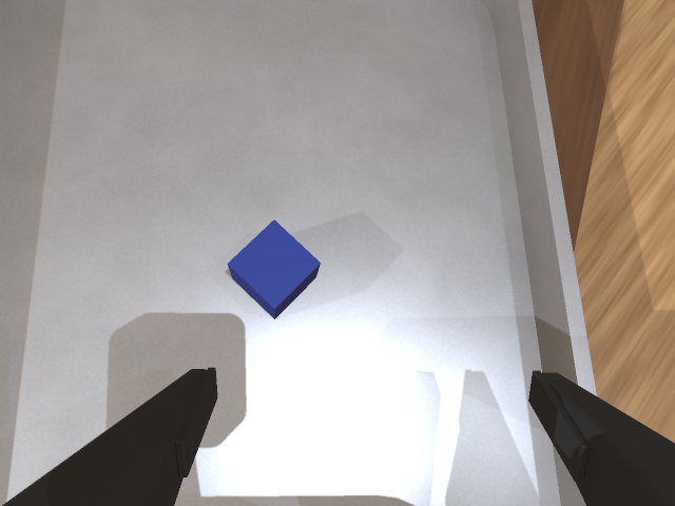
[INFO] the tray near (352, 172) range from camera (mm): 223
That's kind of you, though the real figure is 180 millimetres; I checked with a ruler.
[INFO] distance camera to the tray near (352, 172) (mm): 180
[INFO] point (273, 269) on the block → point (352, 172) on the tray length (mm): 50
